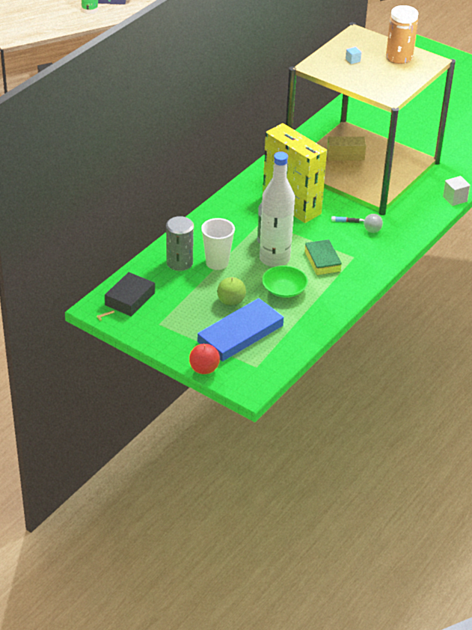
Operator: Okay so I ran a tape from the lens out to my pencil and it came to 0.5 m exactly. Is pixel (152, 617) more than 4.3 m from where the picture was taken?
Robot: No.
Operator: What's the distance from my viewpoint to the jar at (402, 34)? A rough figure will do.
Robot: 3.4 m.
